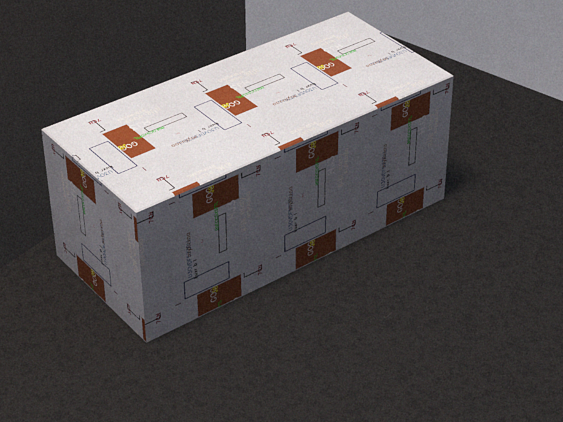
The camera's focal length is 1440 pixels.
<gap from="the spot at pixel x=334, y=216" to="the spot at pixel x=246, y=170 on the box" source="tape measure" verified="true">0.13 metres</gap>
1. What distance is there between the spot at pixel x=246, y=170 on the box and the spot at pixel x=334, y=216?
From what you told me, 0.13 metres.
